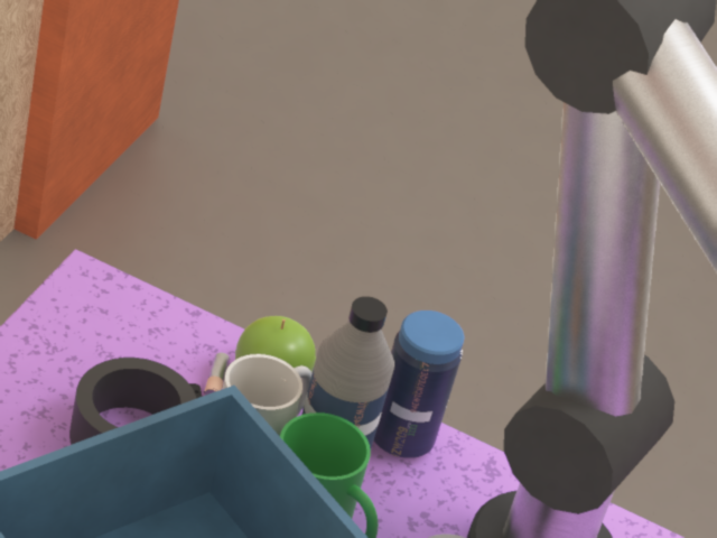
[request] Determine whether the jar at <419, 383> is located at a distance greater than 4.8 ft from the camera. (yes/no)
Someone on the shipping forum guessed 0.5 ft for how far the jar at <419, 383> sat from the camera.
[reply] yes
